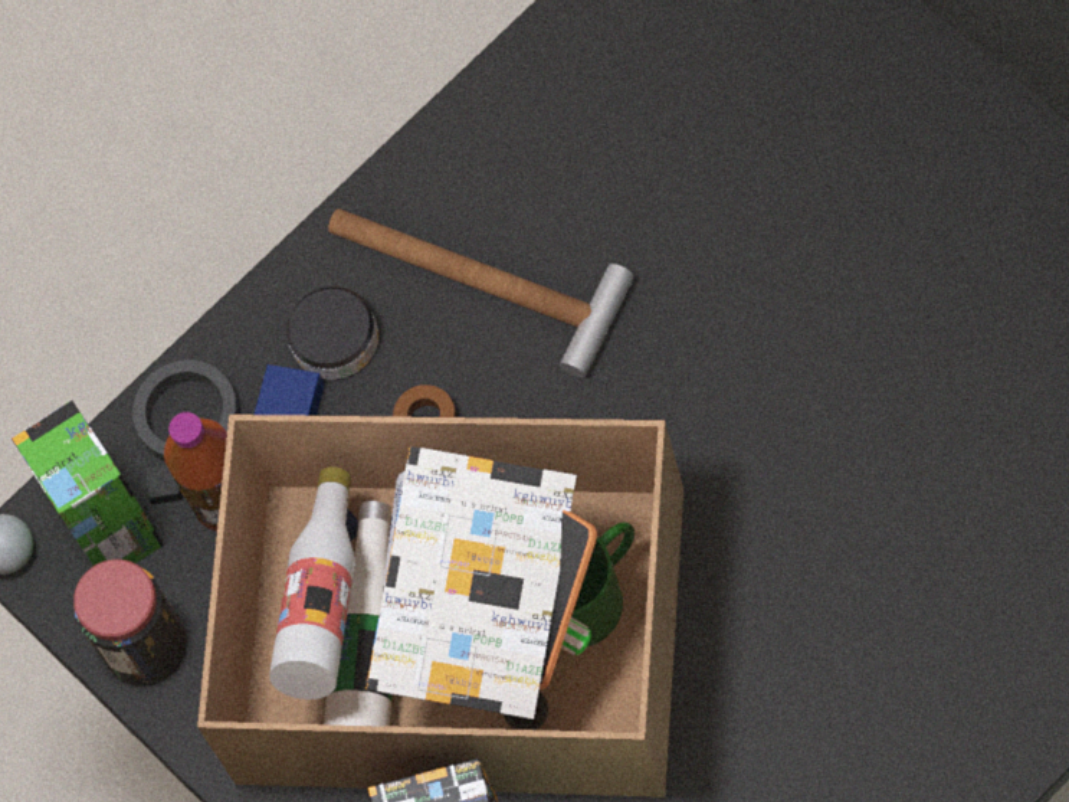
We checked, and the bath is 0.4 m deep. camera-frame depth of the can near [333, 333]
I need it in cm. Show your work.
Physical span ~ 8.2 cm
Opposite edges: (294, 352), (371, 313)
Span in pixels = sqrt((371 - 294)**2 + (352 - 313)**2) = 86 px
Focal length ~ 4260 px
Depth = focal length * physical span / span in pixels = 4260 * 8.2 / 86 = 406.2 cm
